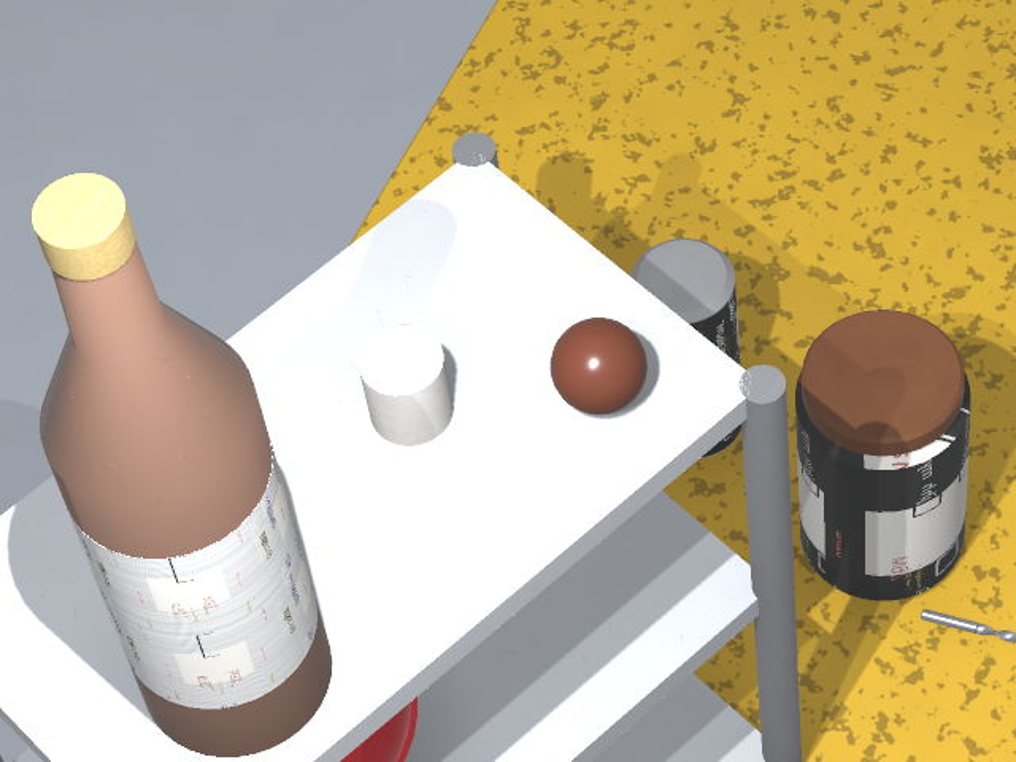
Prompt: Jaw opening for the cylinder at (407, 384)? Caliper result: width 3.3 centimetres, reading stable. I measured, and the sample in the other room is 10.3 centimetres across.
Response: According to the information above, 3.3 centimetres.

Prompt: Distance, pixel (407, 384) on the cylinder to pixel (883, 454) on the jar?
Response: I get 32.7 centimetres.

